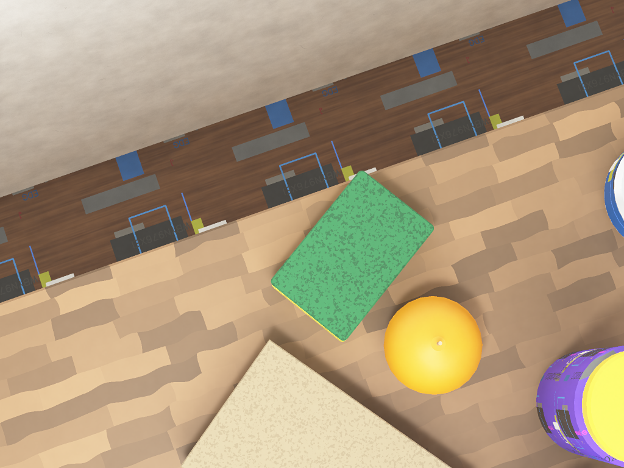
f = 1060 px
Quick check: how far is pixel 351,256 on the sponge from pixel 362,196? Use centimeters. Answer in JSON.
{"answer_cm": 4.4}
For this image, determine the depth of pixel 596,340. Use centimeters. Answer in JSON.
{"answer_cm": 78.1}
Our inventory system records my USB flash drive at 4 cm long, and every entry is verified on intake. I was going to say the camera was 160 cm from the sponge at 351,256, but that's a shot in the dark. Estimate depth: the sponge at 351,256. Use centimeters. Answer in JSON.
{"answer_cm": 76.1}
